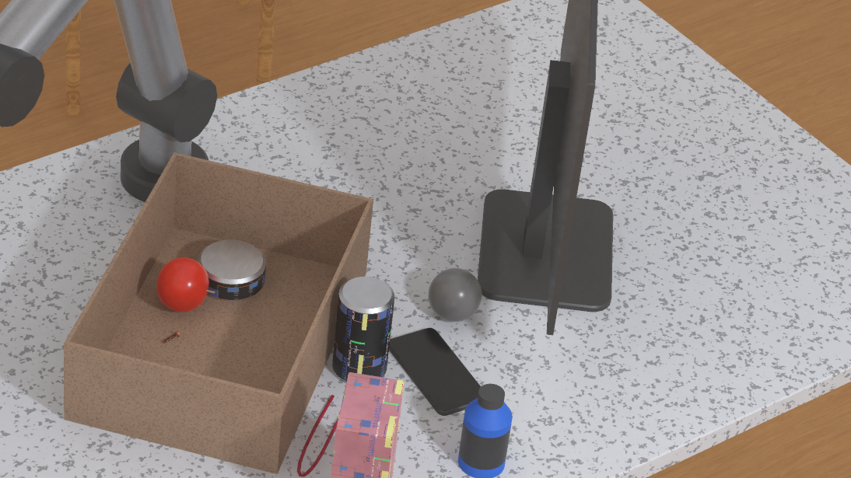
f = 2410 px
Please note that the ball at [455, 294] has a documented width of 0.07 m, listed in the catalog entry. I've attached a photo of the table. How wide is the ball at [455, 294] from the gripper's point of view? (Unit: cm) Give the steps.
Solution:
Actual span ≈ 7.0 cm, as given
No estimate is needed, so the answer is 7.0 cm.
